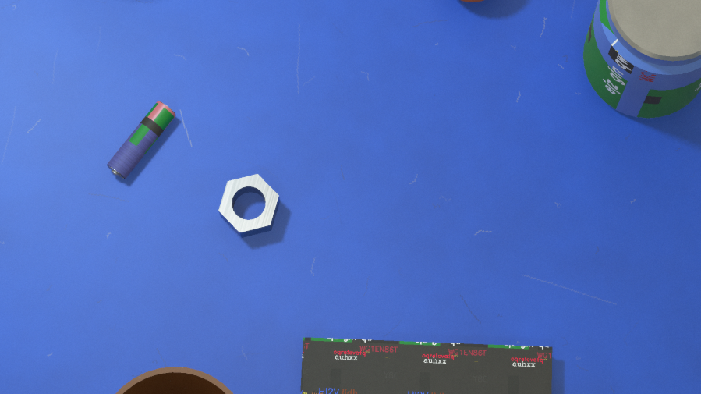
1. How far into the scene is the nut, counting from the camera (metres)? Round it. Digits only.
1.3
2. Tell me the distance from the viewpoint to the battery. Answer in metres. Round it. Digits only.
1.3
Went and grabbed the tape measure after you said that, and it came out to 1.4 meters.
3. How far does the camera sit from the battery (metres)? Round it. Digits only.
1.4
